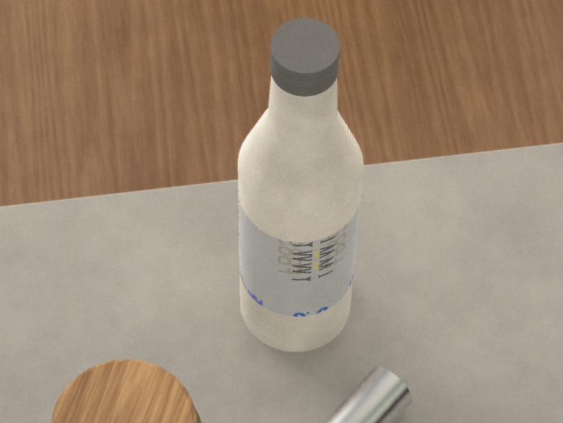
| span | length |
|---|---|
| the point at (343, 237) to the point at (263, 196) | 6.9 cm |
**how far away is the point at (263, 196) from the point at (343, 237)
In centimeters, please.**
6.9 centimeters.

